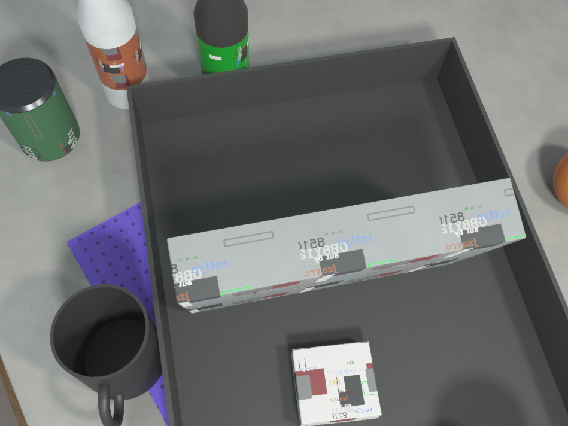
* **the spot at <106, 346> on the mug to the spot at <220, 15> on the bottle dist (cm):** 37
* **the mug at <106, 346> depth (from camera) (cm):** 64.8
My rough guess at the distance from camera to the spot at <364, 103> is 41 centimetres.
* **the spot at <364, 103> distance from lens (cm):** 79.6
